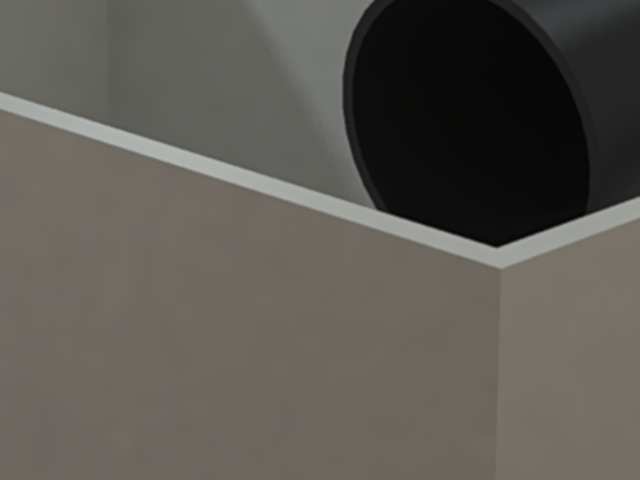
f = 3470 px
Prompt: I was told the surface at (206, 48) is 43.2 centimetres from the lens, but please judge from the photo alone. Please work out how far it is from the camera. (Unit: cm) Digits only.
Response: 101.7

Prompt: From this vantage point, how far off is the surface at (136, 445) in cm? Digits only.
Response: 68.3

